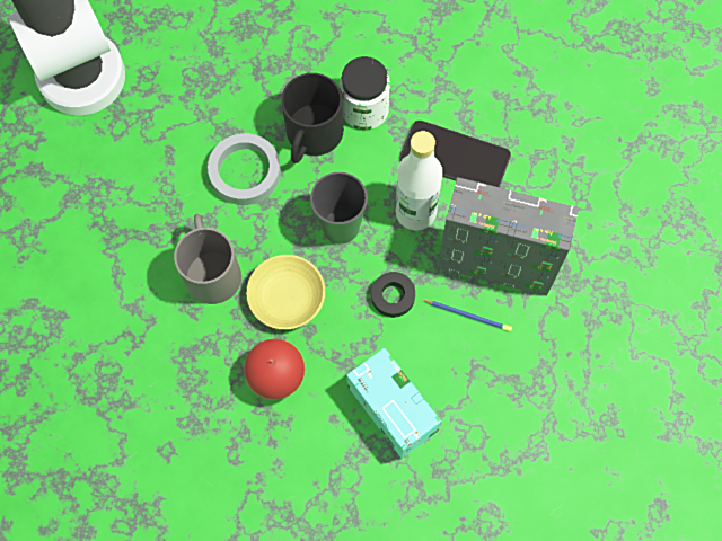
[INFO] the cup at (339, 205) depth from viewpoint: 5.2 ft
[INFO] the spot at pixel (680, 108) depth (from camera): 5.4 ft
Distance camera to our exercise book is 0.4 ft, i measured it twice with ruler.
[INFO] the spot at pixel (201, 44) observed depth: 5.5 ft
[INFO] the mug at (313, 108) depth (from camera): 5.4 ft
